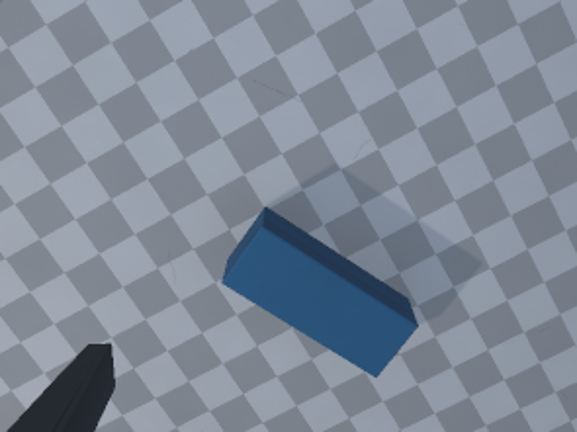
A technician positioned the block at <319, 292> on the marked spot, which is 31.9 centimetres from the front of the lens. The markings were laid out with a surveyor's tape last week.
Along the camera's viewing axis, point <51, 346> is 36.7 centimetres out.
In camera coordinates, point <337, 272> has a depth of 31.8 centimetres.
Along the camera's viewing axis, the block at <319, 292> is 31.9 centimetres out.
